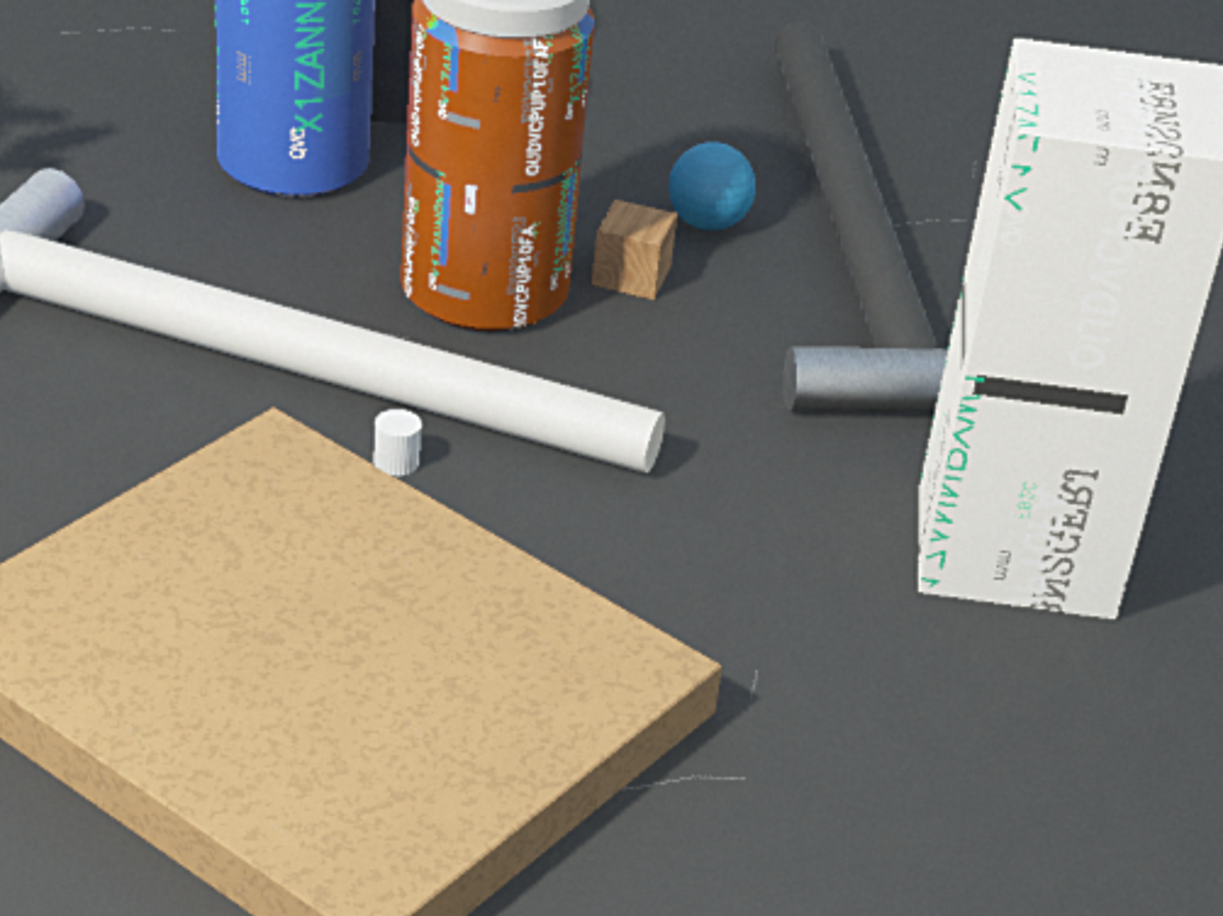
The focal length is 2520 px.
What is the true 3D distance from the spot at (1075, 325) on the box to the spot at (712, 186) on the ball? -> 0.289 m
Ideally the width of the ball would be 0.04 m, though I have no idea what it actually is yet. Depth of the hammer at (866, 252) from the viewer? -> 1.114 m
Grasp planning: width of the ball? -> 0.039 m
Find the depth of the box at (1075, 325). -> 0.884 m
